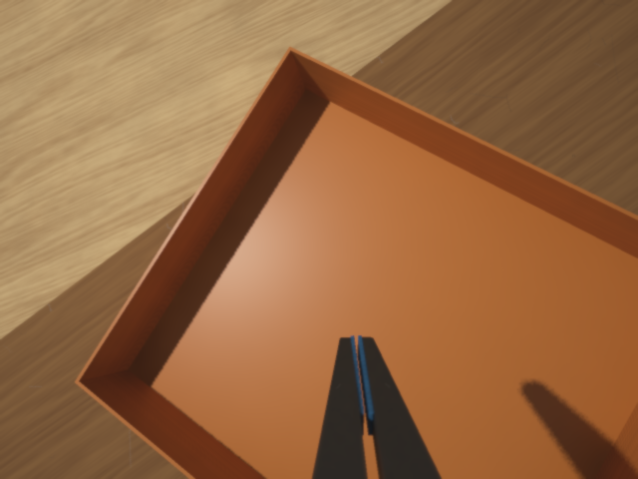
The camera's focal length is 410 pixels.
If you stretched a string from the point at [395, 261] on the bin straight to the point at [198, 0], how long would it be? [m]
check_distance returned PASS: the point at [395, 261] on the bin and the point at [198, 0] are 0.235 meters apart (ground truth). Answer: 0.235 meters
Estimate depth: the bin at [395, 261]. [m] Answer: 0.242 meters from the camera.
